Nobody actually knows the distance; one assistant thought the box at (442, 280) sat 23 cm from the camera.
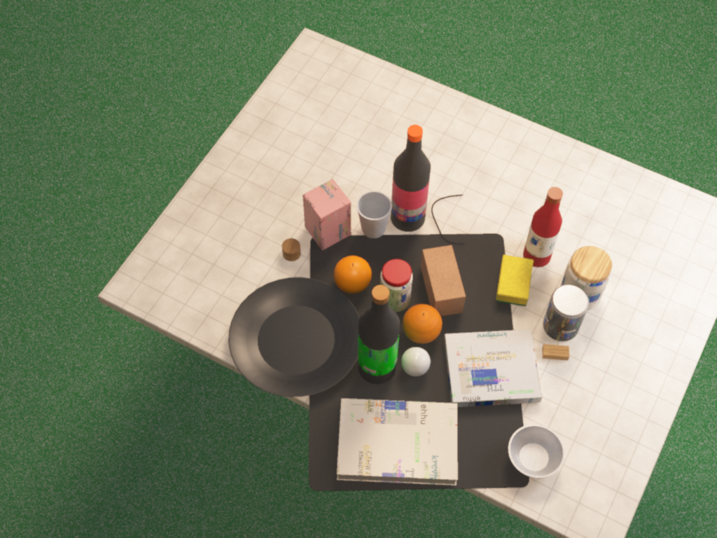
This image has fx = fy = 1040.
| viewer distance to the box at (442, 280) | 209 cm |
